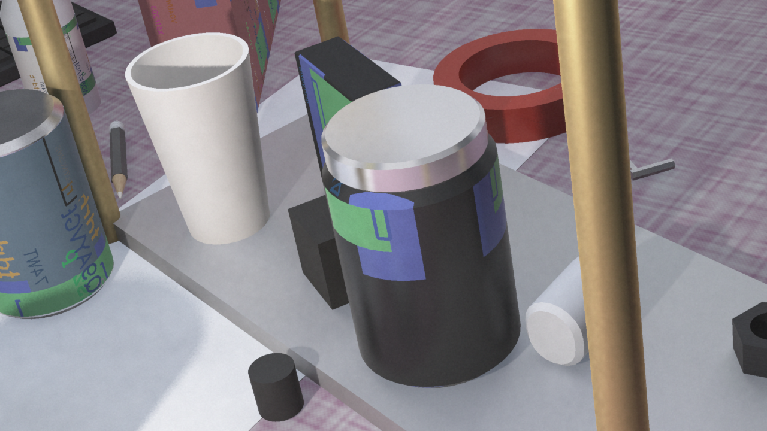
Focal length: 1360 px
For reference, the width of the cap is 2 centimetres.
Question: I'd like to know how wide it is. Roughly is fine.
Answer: 2 centimetres

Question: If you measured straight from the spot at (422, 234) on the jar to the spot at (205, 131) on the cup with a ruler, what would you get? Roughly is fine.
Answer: Approximately 17 centimetres

